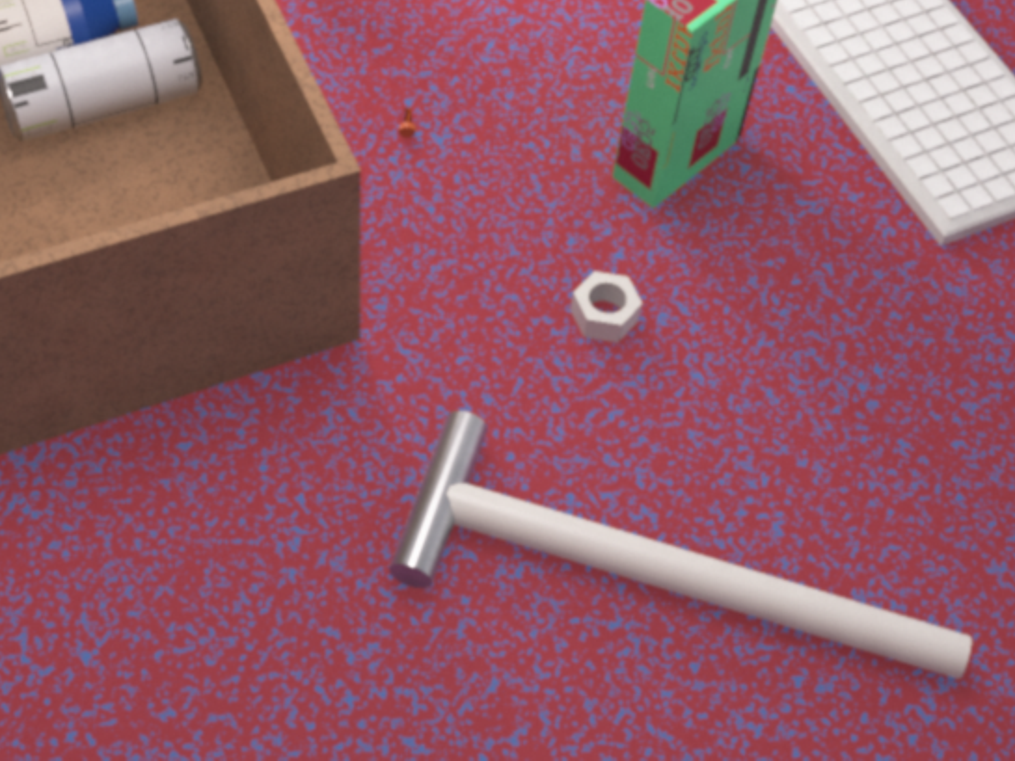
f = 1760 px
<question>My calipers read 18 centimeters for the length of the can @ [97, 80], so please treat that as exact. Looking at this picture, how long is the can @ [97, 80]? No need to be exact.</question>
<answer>18 centimeters</answer>
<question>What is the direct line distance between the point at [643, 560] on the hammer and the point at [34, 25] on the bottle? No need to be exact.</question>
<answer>74 centimeters</answer>
